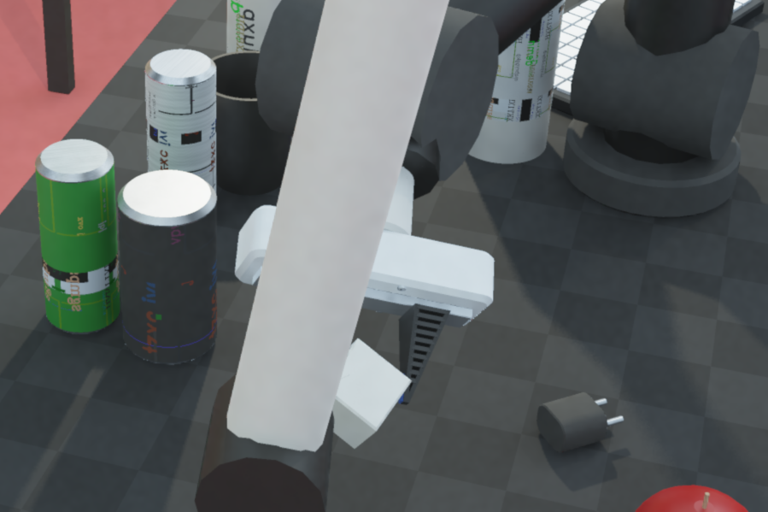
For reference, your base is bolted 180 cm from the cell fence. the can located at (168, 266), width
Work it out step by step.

Distance ≈ 106.9 cm
Edges: (120, 267), (216, 267)
Apparent size = 216 - 120 = 96 px
Focal length ≈ 1590 px
Real size = distance · apparent size / focal length = 106.9 · 96 / 1590 = 6.5 cm
